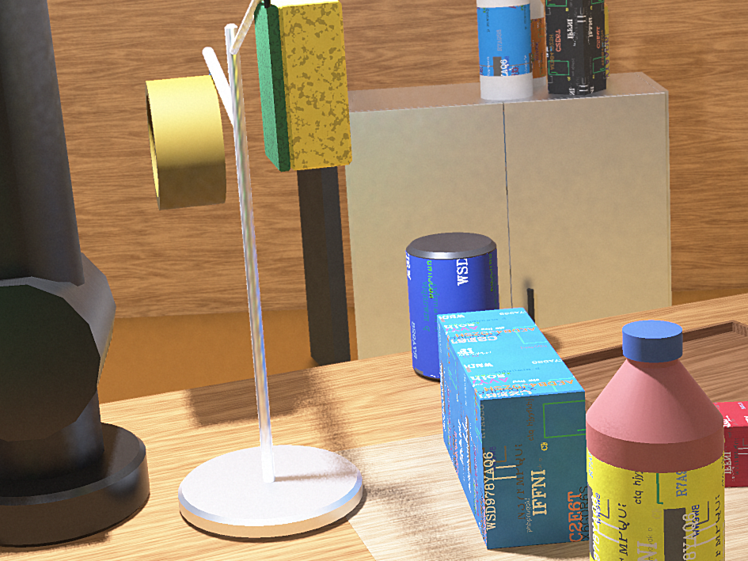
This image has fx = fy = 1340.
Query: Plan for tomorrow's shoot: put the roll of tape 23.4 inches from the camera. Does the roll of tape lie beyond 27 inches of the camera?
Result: Yes.
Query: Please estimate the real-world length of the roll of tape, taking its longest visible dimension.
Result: Approx. 3.6 inches.
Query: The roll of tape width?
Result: Approx. 2 inches.
